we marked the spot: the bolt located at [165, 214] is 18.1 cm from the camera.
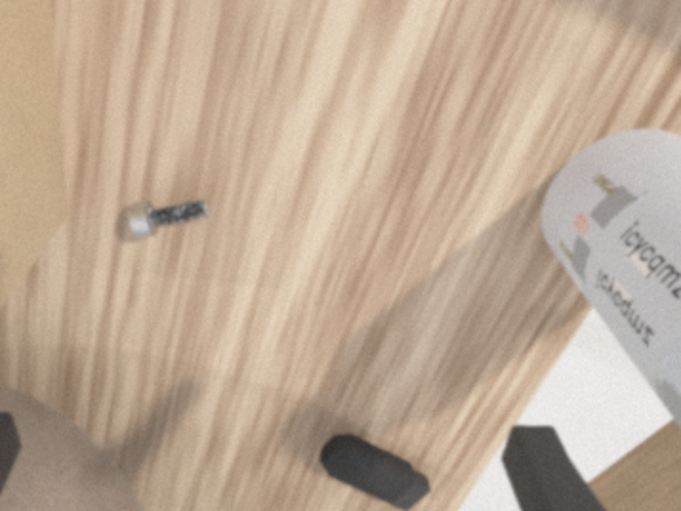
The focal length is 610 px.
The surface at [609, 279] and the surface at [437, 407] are 10.1 cm apart.
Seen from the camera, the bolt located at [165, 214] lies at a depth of 18.1 cm.
